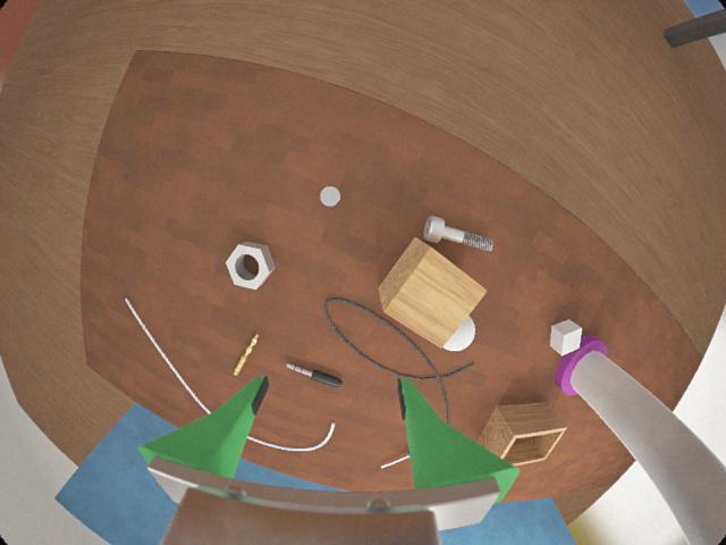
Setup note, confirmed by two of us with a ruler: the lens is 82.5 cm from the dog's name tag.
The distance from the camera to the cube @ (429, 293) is 20.6 cm.
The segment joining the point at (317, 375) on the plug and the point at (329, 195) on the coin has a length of 18.3 cm.
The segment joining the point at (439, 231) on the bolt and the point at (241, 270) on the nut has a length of 18.7 cm.
